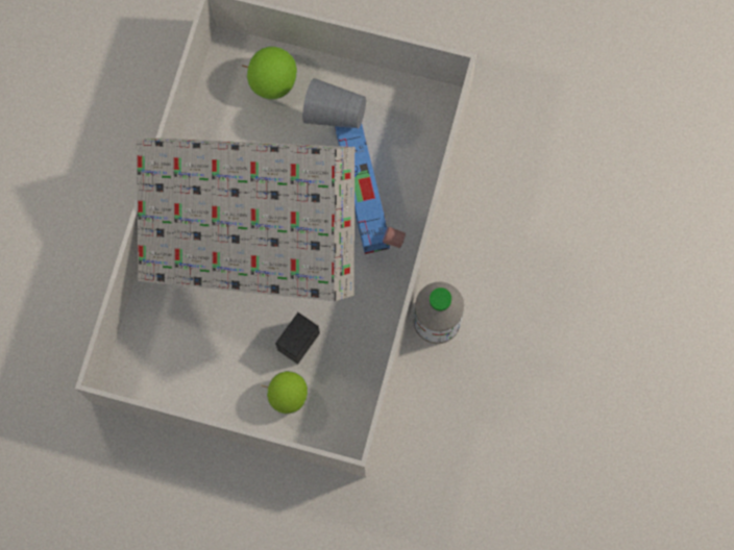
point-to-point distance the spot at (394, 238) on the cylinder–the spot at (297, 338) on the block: 0.19 m
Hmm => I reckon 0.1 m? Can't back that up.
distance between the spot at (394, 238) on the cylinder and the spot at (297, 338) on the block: 0.19 m
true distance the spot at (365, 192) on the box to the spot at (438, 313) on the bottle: 0.23 m
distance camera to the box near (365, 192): 2.16 m
